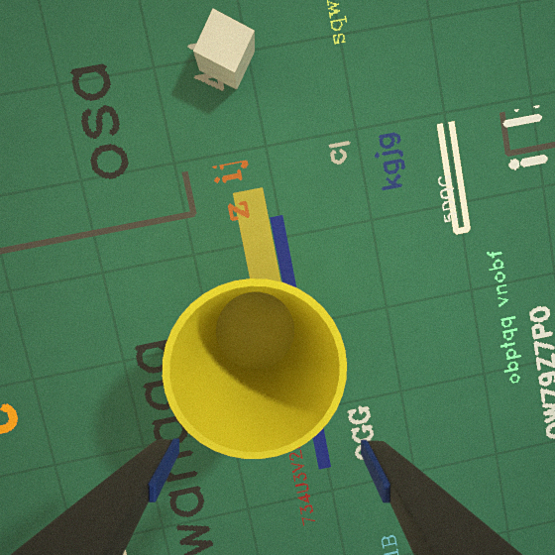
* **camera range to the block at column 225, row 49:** 208 mm.
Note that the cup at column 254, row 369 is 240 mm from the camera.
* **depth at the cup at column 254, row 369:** 240 mm.
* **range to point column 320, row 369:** 188 mm.
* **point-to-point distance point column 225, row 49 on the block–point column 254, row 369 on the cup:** 174 mm.
